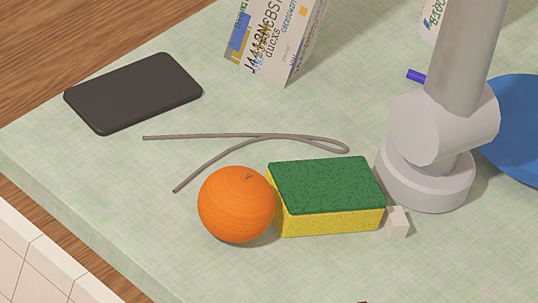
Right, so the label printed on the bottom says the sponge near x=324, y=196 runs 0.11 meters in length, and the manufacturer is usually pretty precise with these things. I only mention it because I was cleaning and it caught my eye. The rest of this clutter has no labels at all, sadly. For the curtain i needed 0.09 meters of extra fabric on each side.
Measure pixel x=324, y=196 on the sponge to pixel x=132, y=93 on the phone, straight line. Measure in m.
About 0.23 meters.
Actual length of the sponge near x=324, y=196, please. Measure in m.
0.11 meters.
